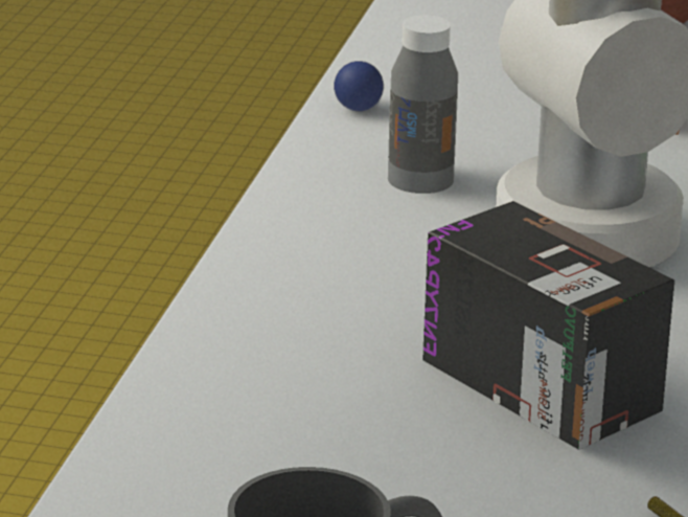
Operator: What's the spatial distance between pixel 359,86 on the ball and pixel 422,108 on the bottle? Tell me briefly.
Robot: They're about 12.8cm apart.
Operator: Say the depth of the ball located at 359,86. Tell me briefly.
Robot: Somewhere near 166.1cm.
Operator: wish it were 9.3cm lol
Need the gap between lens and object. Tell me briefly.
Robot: Its depth is about 166.1cm.
